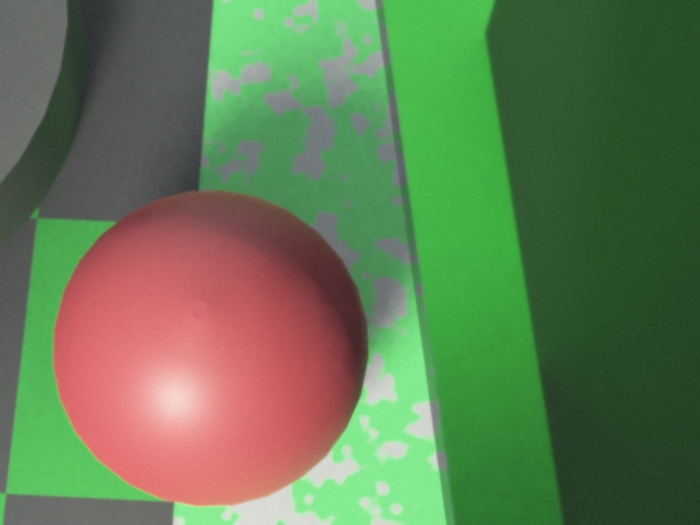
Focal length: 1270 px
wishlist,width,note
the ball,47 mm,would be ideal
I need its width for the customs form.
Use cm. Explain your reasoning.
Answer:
Depth ≈ 21.9 cm
Opposite edges: (57, 317), (364, 379)
Apparent size = sqrt((364 - 57)^2 + (379 - 317)^2) = 313 px
True size = depth * apparent size / focal length = 21.9 * 313 / 1270 = 5.4 cm
